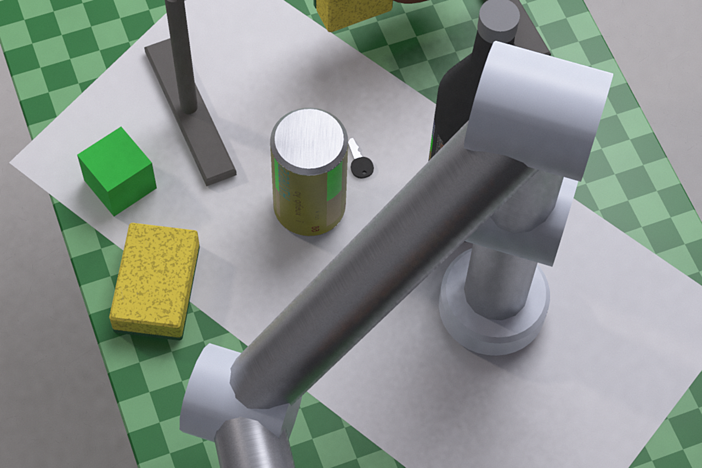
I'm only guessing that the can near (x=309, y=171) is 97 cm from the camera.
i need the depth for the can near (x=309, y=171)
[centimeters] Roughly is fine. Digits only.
128
